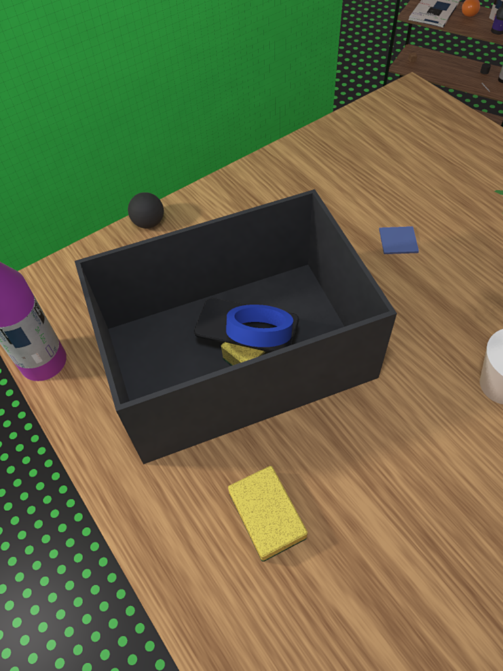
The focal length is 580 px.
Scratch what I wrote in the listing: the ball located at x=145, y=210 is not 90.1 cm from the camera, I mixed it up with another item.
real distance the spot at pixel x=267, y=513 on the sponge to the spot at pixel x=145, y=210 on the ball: 58.5 cm
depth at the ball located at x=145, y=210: 105.2 cm
